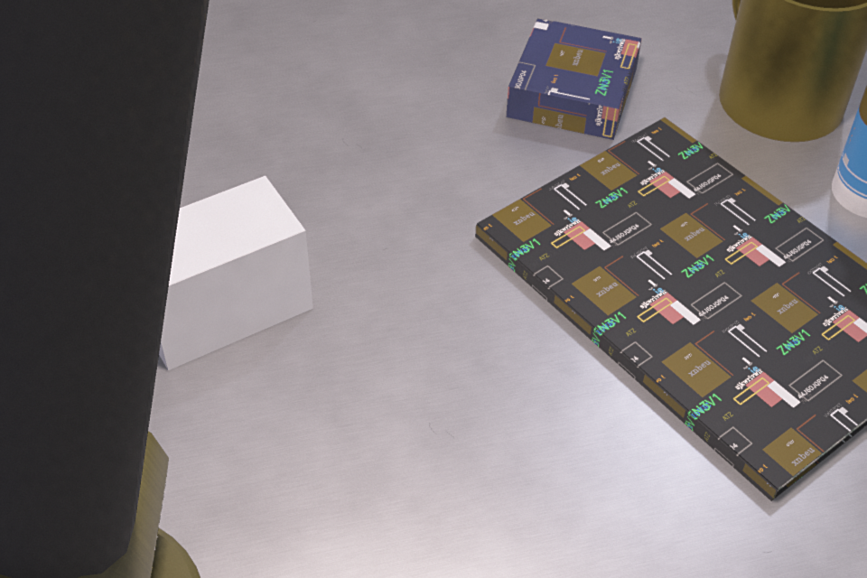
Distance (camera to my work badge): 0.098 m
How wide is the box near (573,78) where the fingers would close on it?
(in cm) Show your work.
Depth: about 82.1 cm
Edges: (517, 65), (629, 89)
Size in pixels = sqrt((629 - 517)^2 + (89 - 65)^2) = 115 px
Focal length: about 1210 px
Real size = depth * size in pixels / focal length = 82.1 * 115 / 1210 = 7.8 cm
